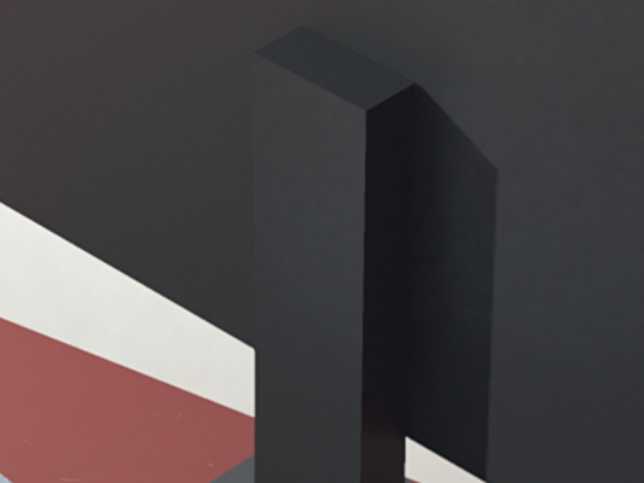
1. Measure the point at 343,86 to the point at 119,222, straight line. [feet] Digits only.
0.6
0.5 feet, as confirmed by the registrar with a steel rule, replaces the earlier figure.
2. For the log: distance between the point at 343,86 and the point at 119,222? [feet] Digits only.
0.5
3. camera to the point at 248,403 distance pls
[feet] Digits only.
5.3
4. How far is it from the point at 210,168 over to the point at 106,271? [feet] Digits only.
1.2
